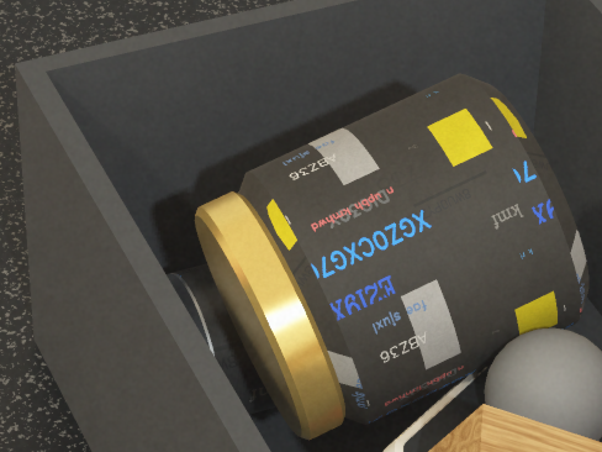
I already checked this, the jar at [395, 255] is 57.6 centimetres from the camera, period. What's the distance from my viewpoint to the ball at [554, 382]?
57.7 centimetres
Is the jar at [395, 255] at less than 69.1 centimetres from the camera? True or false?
true
